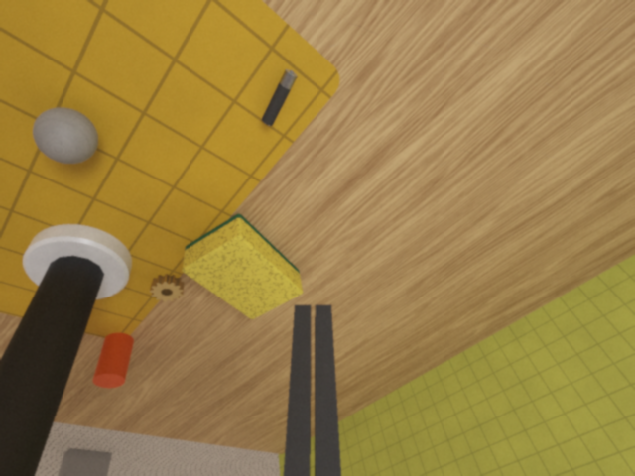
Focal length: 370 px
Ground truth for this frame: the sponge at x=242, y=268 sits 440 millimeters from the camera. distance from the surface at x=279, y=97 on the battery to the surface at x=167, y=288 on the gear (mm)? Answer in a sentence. The vector from the surface at x=279, y=97 on the battery to the surface at x=167, y=288 on the gear has a length of 290 millimeters.
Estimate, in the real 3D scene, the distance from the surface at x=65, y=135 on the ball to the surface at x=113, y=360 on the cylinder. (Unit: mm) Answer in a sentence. Measured point to point, the surface at x=65, y=135 on the ball and the surface at x=113, y=360 on the cylinder are 343 millimeters apart.
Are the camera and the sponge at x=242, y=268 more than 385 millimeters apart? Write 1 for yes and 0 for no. 1
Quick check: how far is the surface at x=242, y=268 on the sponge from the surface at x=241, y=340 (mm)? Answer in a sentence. The segment joining the surface at x=242, y=268 on the sponge and the surface at x=241, y=340 has a length of 226 millimeters.
